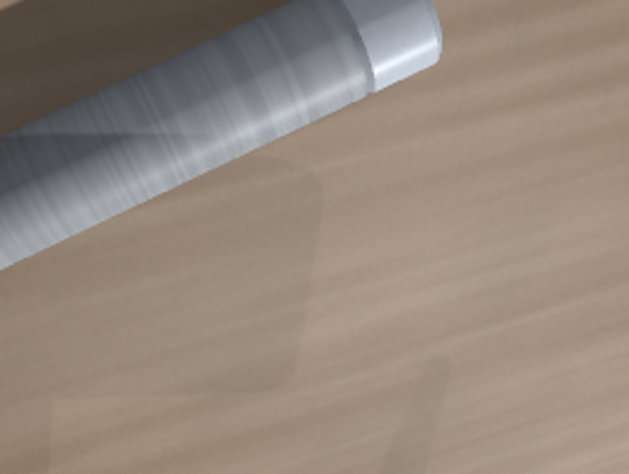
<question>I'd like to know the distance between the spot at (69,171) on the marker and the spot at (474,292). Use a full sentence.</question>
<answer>The segment joining the spot at (69,171) on the marker and the spot at (474,292) has a length of 0.074 metres.</answer>
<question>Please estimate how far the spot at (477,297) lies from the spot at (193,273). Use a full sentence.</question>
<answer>The vector from the spot at (477,297) to the spot at (193,273) has a length of 0.048 metres.</answer>
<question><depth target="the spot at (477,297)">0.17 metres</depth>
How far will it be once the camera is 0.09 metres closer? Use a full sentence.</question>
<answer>It works out to 0.08 metres.</answer>
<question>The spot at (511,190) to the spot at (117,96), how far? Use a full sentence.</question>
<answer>The 3D distance between the spot at (511,190) and the spot at (117,96) comes to 0.063 metres.</answer>
